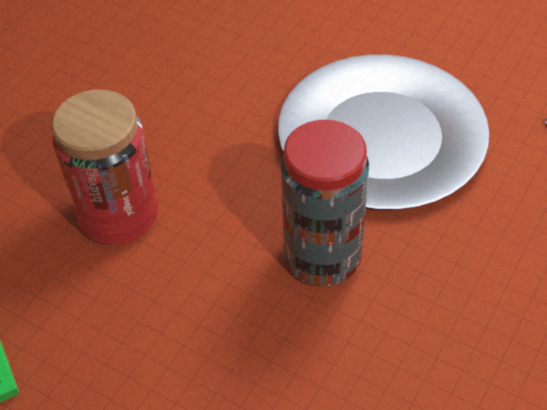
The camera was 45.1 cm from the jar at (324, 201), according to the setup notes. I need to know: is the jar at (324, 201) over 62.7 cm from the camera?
nope
